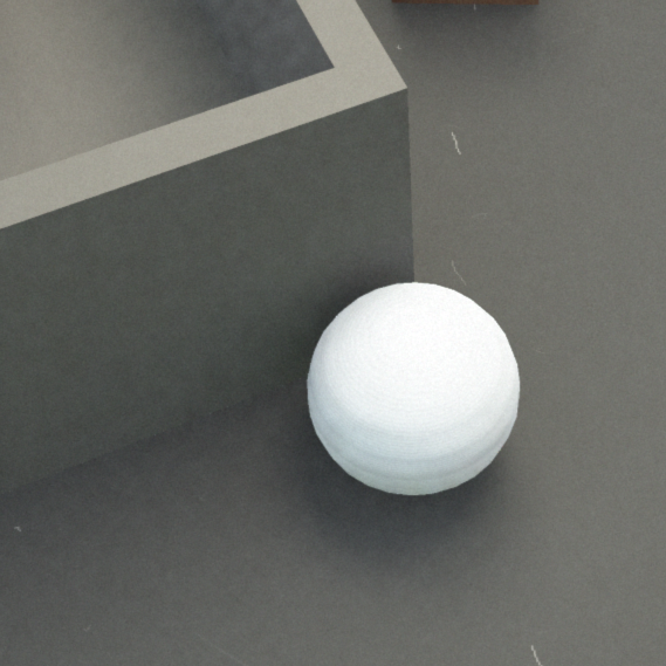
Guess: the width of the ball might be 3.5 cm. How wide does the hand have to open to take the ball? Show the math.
Depth ≈ 29.0 cm
Edge pixels: (308, 389), (519, 389)
Apparent size = 519 - 308 = 211 px
Focal length ≈ 1580 px
Physical size = depth × apparent size / focal length = 29.0 × 211 / 1580 = 3.9 cm
